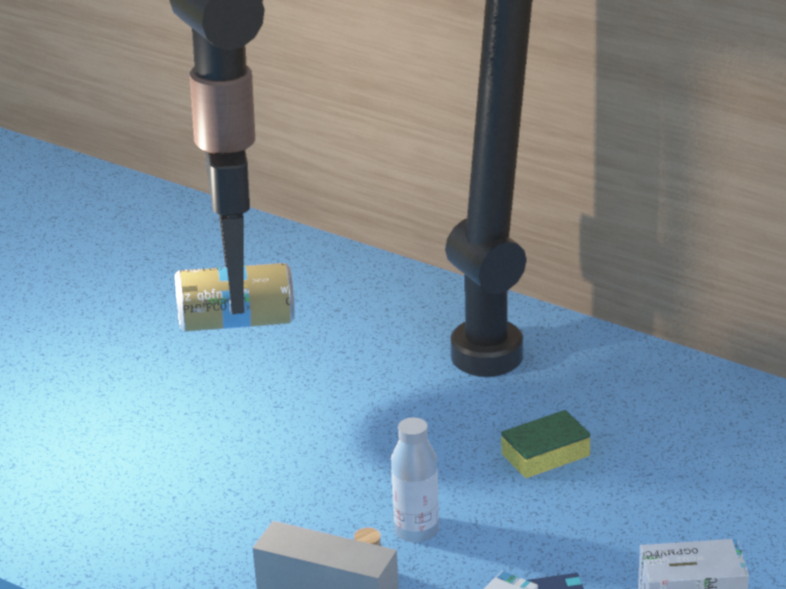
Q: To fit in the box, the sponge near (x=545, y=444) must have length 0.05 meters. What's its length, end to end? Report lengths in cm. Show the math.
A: Distance ≈ 216.8 cm
Opposite edges: (506, 457), (585, 429)
Apparent size = sqrt((585 - 506)^2 + (457 - 429)^2) = 84 px
Focal length ≈ 1920 px
Real size = distance * apparent size / focal length = 216.8 * 84 / 1920 = 9.5 cm
